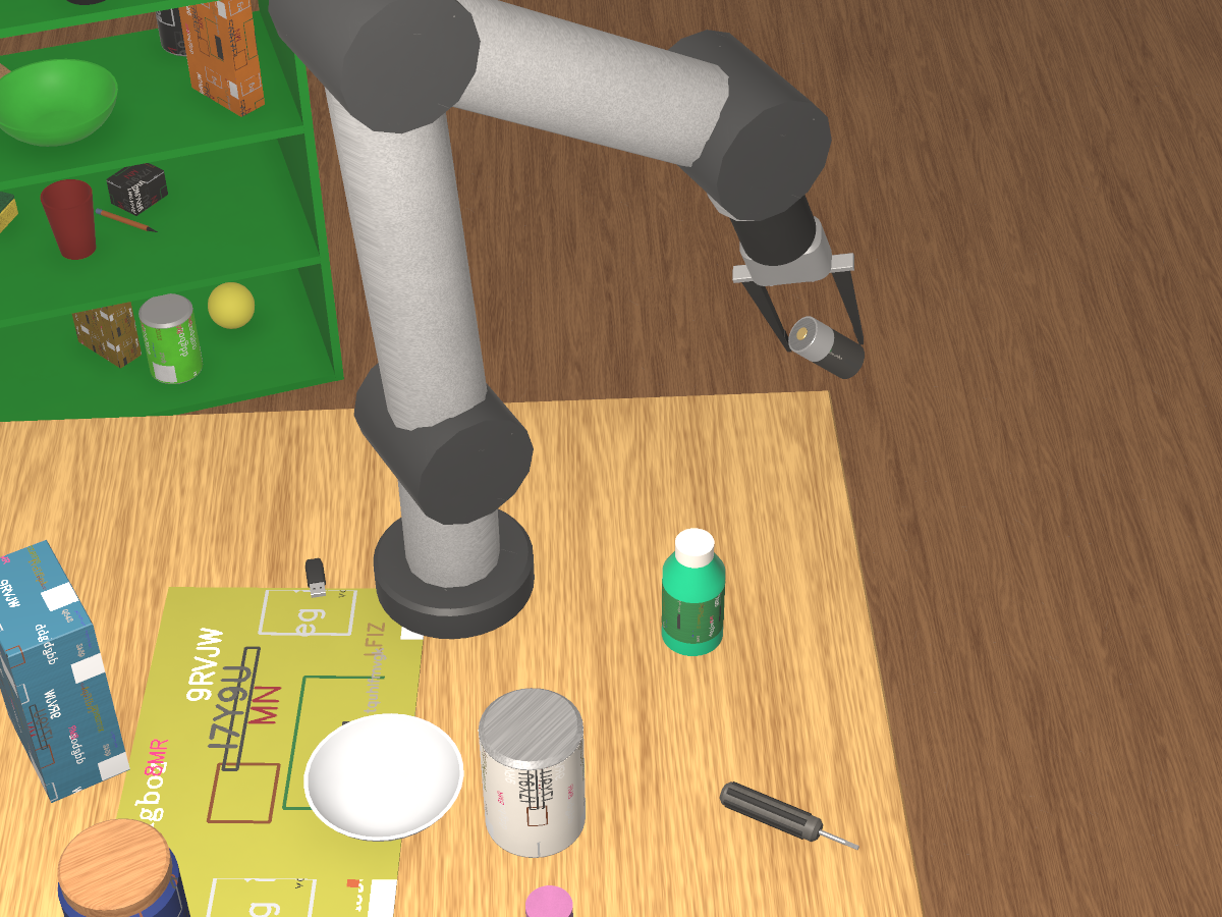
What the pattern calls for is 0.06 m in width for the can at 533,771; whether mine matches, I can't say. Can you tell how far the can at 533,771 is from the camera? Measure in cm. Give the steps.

Physical size ≈ 7.2 cm
Edges: (482, 775), (584, 770)
Size in the image = √((584 − 482)² + (775 − 770)²) = 102 px
Focal length ≈ 2170 px
Distance from the camera = focal length × physical size ÷ size in the image = 2170 × 7.2 ÷ 102 = 153.2 cm
